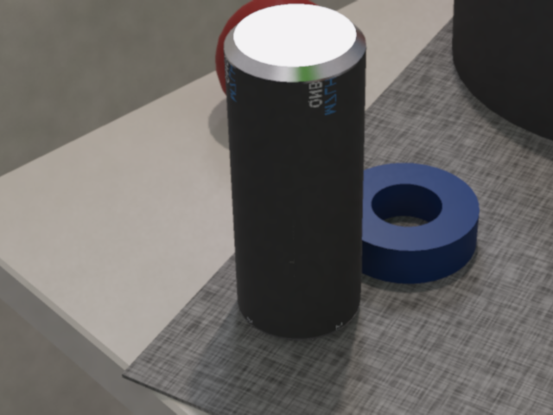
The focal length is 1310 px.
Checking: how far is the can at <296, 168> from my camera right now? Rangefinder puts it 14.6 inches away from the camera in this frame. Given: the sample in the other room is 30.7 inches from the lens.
14.6 inches.
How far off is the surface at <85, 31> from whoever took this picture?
23.7 inches.
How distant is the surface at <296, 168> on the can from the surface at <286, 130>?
0.5 inches.
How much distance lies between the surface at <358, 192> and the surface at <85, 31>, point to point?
9.9 inches.
